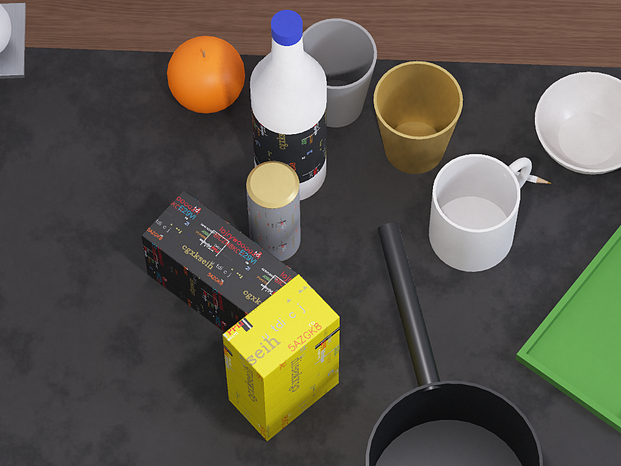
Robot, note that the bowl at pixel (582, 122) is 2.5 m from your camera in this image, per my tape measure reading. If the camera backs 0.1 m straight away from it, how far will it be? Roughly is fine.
2.6 m

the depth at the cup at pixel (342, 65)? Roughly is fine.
2.5 m

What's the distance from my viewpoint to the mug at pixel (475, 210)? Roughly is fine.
2.5 m

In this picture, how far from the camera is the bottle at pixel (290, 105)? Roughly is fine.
2.3 m

